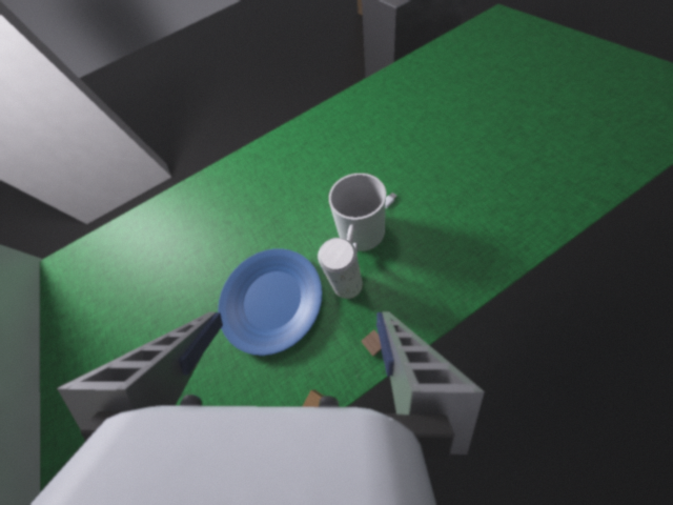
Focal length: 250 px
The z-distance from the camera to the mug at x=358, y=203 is 0.493 m.
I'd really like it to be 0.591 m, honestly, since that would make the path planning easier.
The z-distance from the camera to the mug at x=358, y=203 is 0.493 m.
